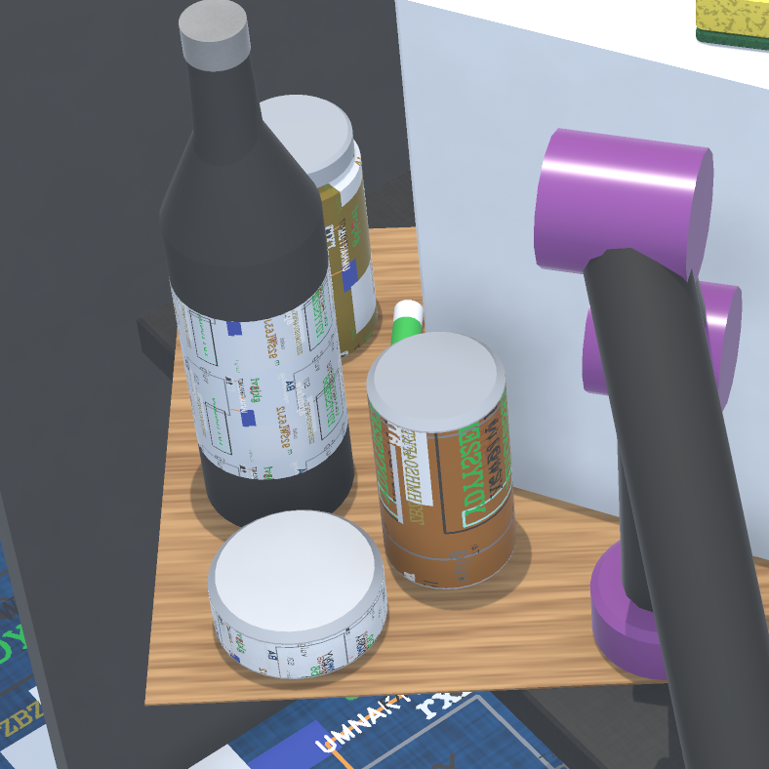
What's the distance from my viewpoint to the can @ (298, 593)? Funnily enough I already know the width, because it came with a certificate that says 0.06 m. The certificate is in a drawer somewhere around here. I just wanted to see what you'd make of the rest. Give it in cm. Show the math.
Physical size ≈ 6.0 cm (your figure)
Opposite edges: (210, 605), (385, 583)
Apparent size = √((385 - 210)² + (605 - 583)²) = 176 px
Focal length ≈ 3140 px
Distance = focal length · physical size / apparent size = 3140 · 6.0 / 176 = 107.0 cm
